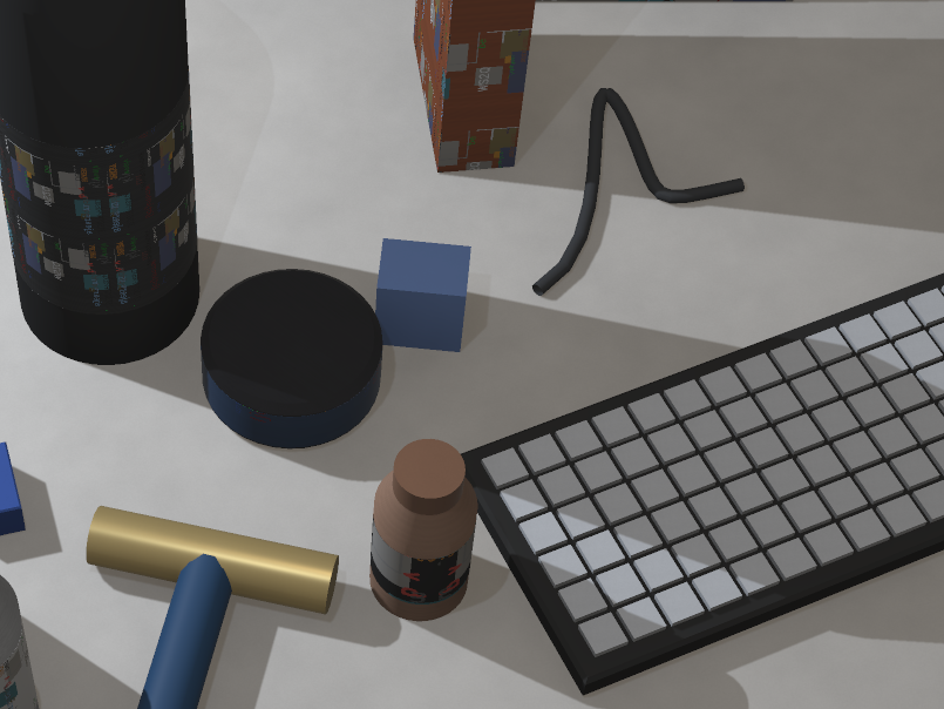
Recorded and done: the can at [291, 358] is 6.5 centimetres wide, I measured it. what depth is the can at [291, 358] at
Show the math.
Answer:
Real size ≈ 6.5 cm (from the question)
Edges: (202, 358), (381, 358)
Size in the image = 381 − 202 = 179 px
Focal length ≈ 2290 px
Distance from the camera = focal length × real size ÷ size in the image = 2290 × 6.5 ÷ 179 = 83.2 cm
